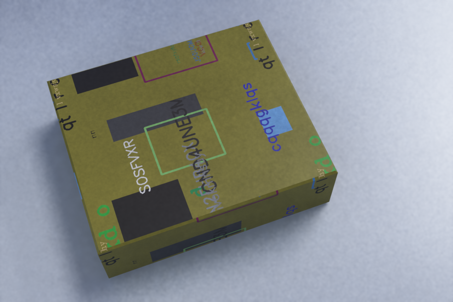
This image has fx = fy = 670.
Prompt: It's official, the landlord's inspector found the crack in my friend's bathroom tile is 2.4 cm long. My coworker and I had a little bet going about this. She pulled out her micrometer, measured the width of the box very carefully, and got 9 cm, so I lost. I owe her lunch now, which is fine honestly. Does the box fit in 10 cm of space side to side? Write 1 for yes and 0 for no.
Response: 1

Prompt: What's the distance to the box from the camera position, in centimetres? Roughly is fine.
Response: 25

